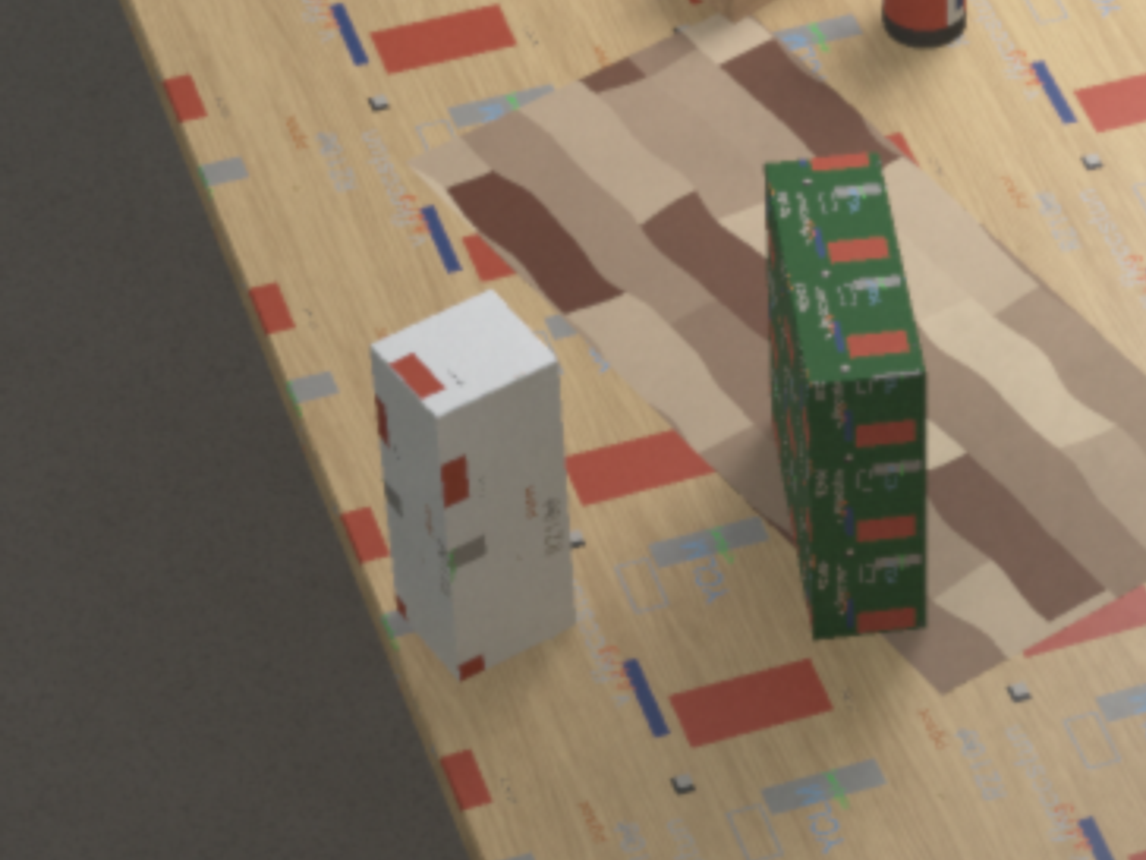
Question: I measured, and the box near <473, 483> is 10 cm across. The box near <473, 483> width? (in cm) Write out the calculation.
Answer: Real size ≈ 10.0 cm (from the question)
So the width is 10.0 cm.
